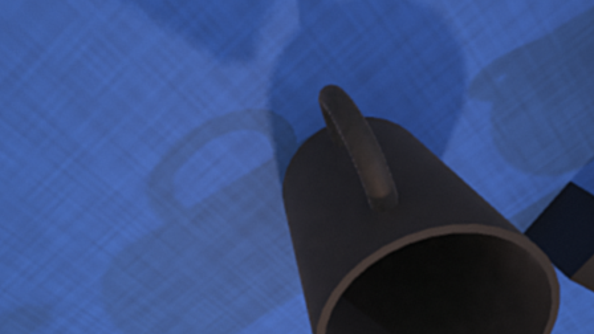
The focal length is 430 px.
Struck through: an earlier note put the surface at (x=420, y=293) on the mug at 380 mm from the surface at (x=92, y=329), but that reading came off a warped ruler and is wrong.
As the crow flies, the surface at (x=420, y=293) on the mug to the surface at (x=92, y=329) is 206 mm.
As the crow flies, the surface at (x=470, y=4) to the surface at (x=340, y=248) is 148 mm.
